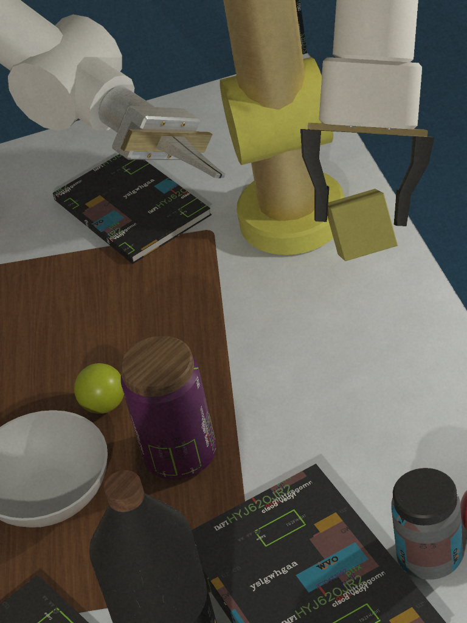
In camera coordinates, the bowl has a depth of 1.6 meters.
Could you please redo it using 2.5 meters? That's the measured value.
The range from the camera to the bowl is 2.5 meters.
